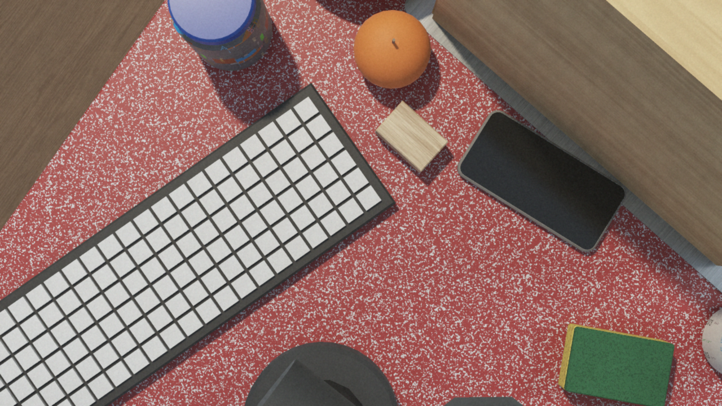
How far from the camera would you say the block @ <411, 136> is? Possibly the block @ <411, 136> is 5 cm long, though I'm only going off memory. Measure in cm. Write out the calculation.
Real span ~ 5.3 cm
Opposite edges: (388, 116), (433, 157)
Span in pixels = sqrt((433 - 388)**2 + (157 - 116)**2) = 61 px
Focal length ~ 920 px
Depth = focal length * real span / span in pixels = 920 * 5.3 / 61 = 79.9 cm
